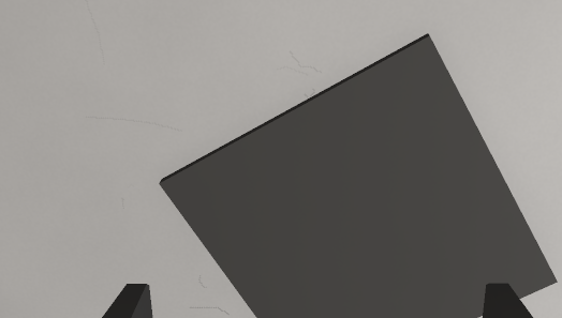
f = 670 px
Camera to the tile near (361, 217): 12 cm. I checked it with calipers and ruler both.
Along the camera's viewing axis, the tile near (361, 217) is 12 cm out.
